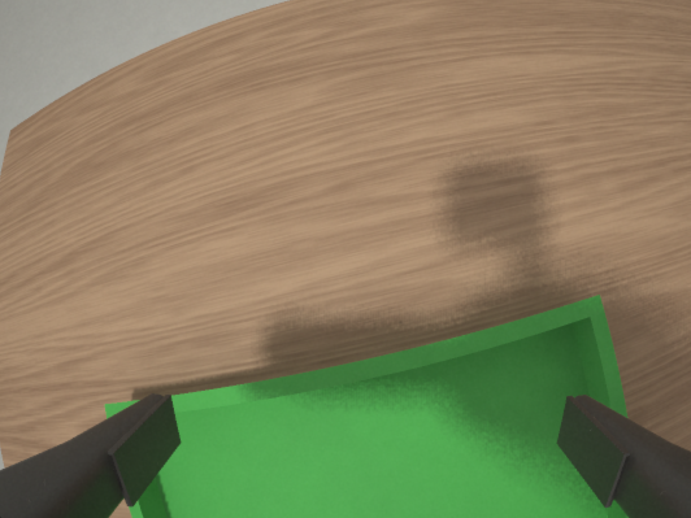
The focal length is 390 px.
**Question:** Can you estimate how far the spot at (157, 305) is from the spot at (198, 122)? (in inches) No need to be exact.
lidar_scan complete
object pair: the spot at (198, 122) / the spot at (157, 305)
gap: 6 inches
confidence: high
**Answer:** 6 inches

